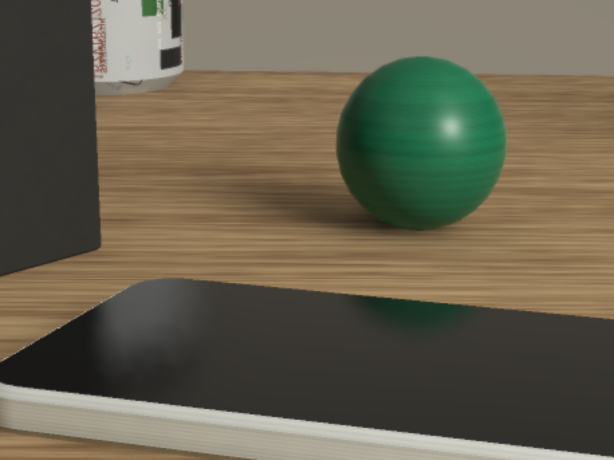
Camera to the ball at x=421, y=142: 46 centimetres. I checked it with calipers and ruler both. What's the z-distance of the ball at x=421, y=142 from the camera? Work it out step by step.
Depth = 46.0 cm (your figure)
No estimate is needed, so the answer is 46.0 cm.
